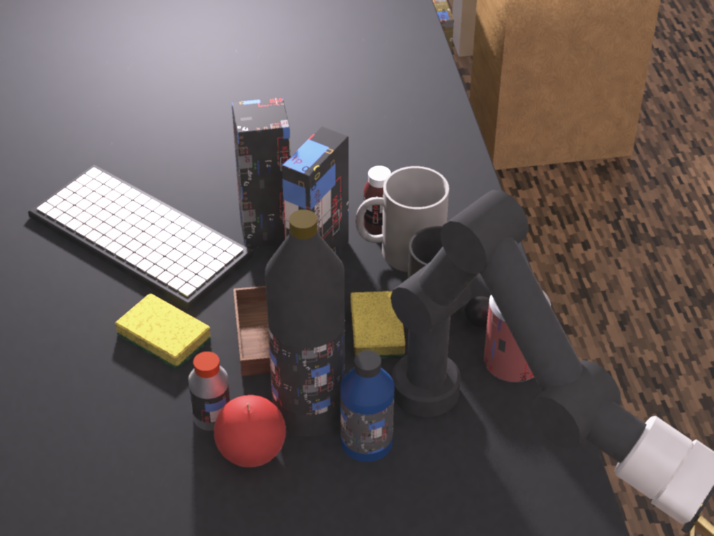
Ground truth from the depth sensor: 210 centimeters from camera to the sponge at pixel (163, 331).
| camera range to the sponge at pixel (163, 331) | 210 centimeters |
